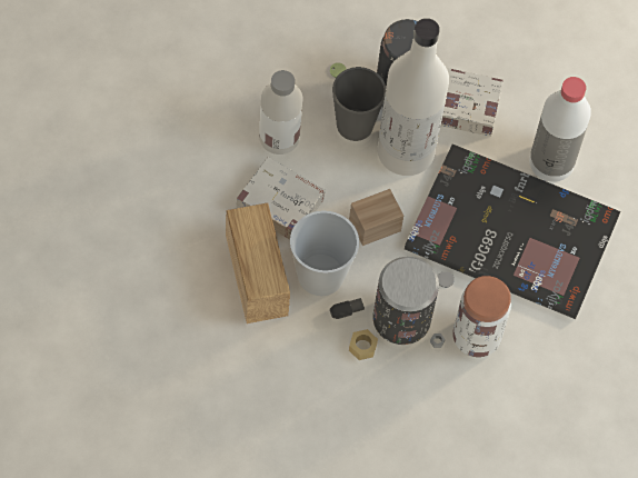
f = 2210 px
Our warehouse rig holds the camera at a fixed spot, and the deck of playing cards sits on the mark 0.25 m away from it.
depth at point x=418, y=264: 2.7 m
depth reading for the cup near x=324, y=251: 2.82 m
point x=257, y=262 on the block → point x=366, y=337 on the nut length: 0.17 m
